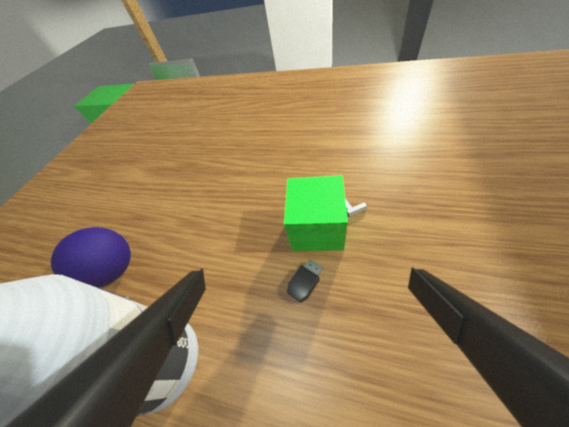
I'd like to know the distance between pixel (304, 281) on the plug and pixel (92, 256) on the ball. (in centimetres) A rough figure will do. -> 18
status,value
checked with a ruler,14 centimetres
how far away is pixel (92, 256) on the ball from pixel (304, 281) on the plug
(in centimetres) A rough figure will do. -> 14
